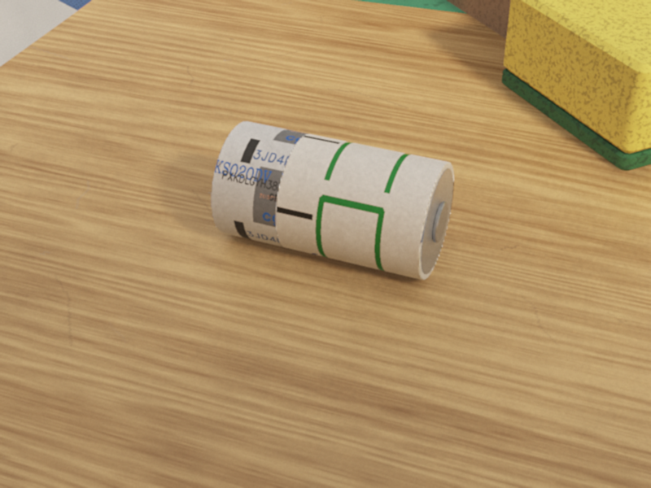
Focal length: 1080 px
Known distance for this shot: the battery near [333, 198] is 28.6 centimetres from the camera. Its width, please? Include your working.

Depth: about 28.6 cm (from the question)
Endpoints: (319, 254), (342, 141)
Span in the image = sqrt((342 - 319)^2 + (254 - 141)^2) = 115 px
True span = depth * span in the image / focal length = 28.6 * 115 / 1080 = 3.0 cm
